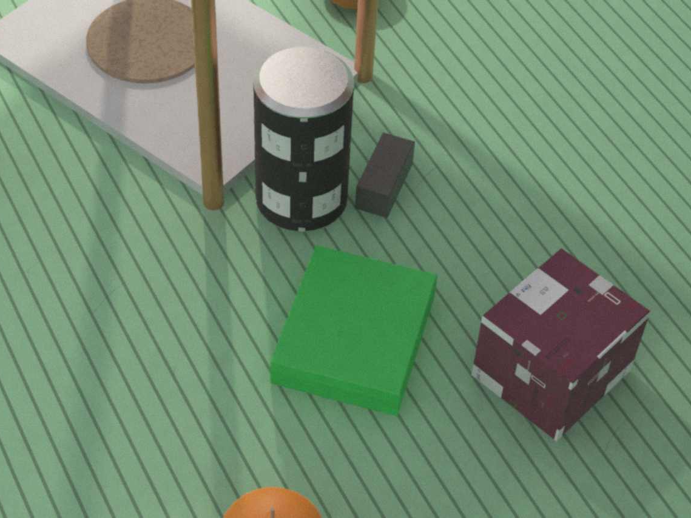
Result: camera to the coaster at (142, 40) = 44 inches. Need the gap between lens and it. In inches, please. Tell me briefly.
According to the information above, 44 inches.
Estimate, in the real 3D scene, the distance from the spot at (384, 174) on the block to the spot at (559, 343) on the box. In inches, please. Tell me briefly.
I get 8.2 inches.
